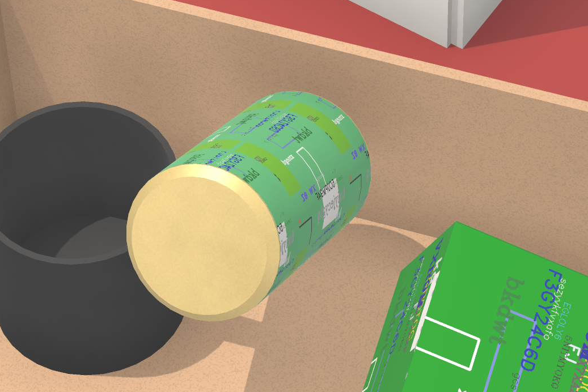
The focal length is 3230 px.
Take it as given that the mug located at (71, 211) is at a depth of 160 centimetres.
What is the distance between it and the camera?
160 centimetres

